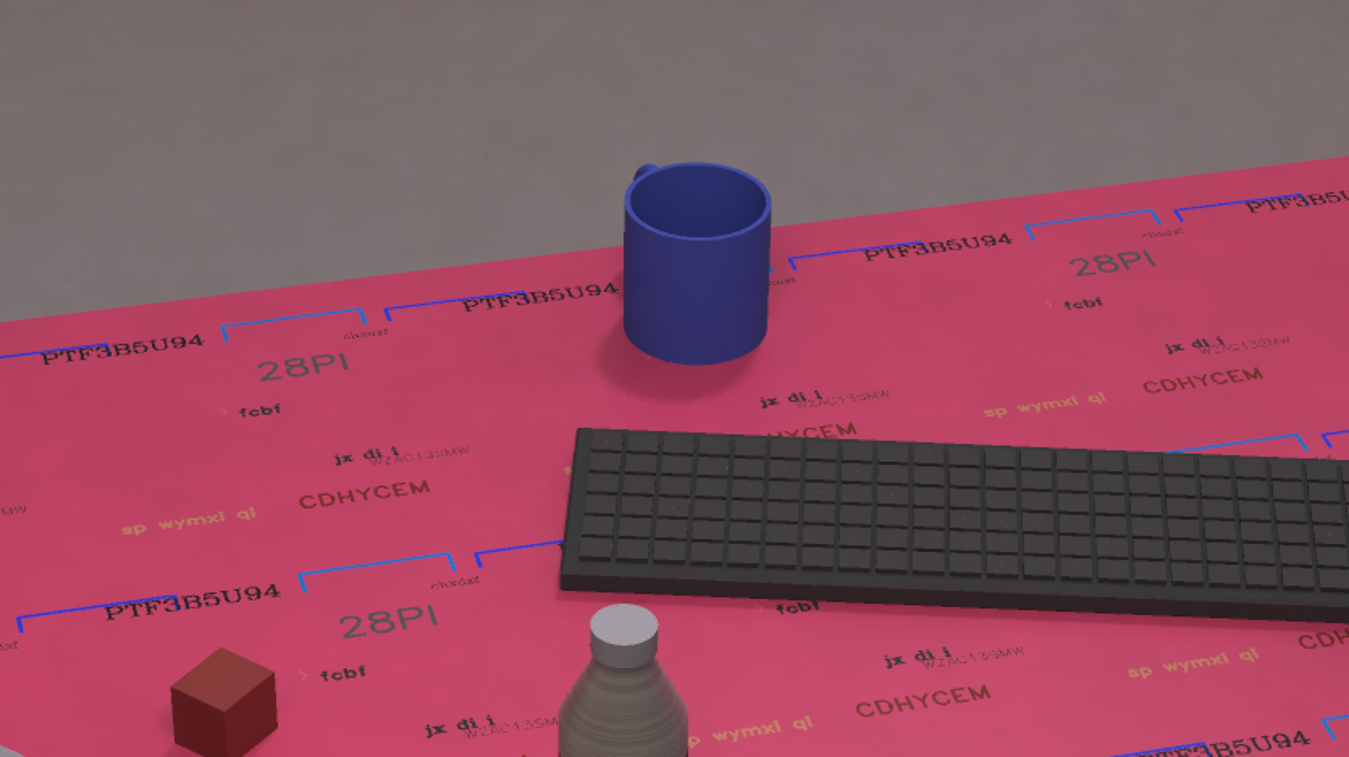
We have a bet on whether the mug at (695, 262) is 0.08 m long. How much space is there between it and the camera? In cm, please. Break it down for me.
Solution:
Actual span ≈ 11.5 cm
Edge pixels: (697, 163), (697, 363)
Span in the image = 363 - 163 = 200 px
Focal length ≈ 4160 px
Distance from the camera = focal length × actual span / span in the image = 4160 × 11.5 / 200 = 239.2 cm
